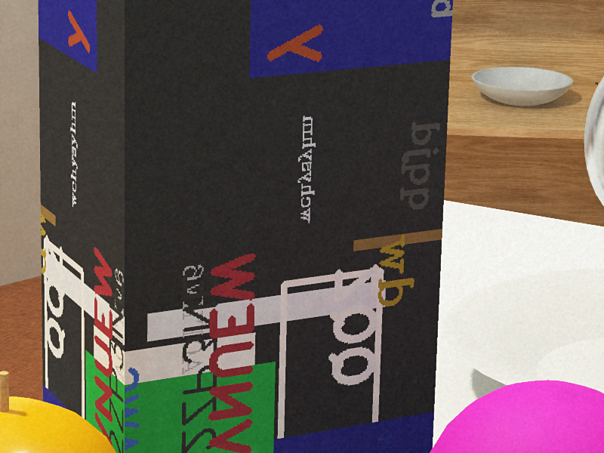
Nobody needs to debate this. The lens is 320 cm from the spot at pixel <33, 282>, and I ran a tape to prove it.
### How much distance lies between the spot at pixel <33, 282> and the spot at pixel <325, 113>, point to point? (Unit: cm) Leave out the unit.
270

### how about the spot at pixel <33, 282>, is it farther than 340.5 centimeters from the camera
No.

